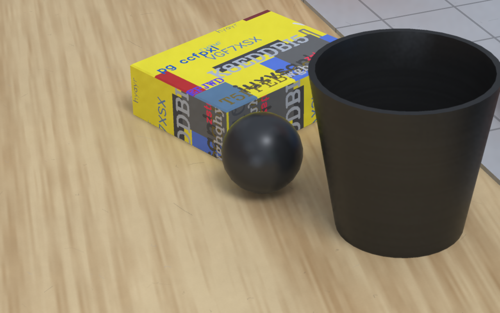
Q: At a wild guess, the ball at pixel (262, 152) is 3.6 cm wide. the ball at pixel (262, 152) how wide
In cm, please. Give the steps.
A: Depth ≈ 65.9 cm
Edges: (221, 152), (302, 152)
Apparent span = 302 - 221 = 81 px
Focal length ≈ 1410 px
Real span = depth * apparent span / focal length = 65.9 * 81 / 1410 = 3.8 cm
